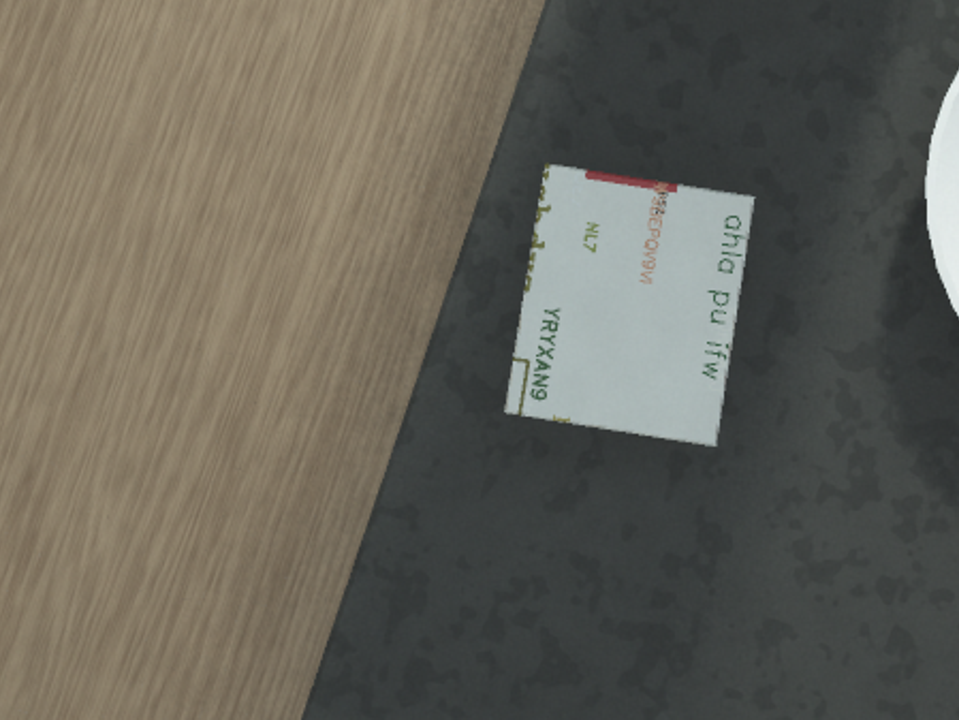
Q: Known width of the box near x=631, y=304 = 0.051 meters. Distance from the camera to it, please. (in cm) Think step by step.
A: True span = 5.1 cm, as given
Opposite edges: (526, 288), (733, 321)
Span in pixels = √((733 − 526)² + (321 − 288)²) = 210 px
Focal length ≈ 1700 px
Depth = focal length × true span ÷ span in pixels = 1700 × 5.1 ÷ 210 = 41.3 cm
